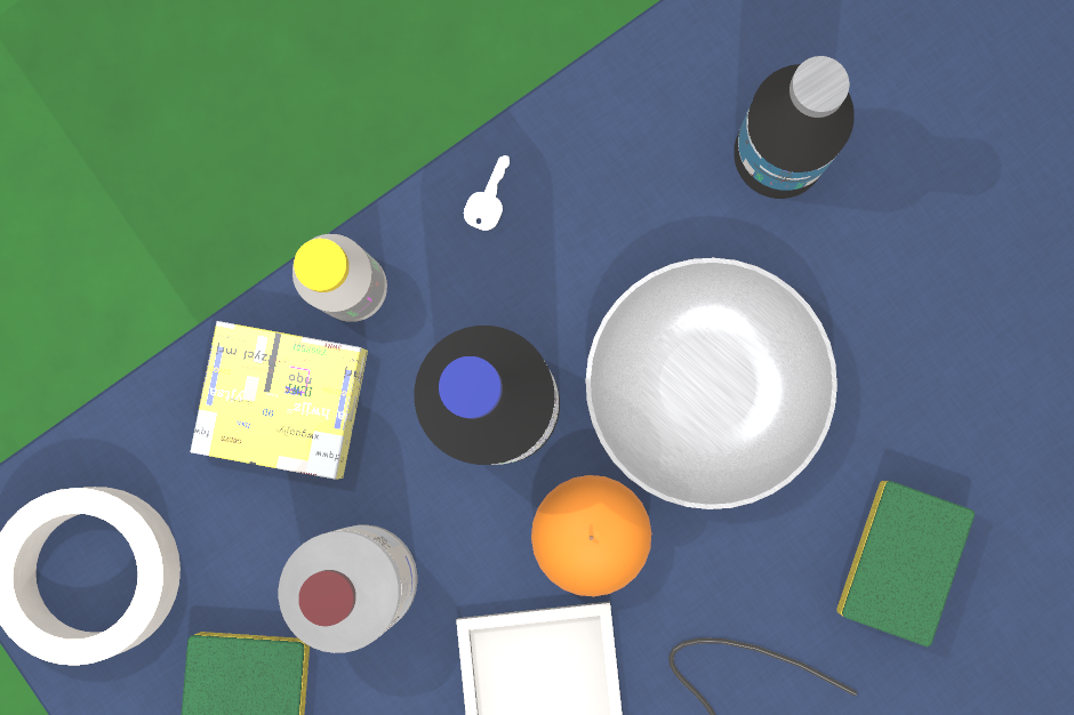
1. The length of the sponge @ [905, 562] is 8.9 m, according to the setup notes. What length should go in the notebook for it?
I think there's been a mix-up: it looks like 8.9 centimeters, not 8.9 m.
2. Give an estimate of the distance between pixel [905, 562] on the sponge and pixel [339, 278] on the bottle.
approximately 39.2 centimeters
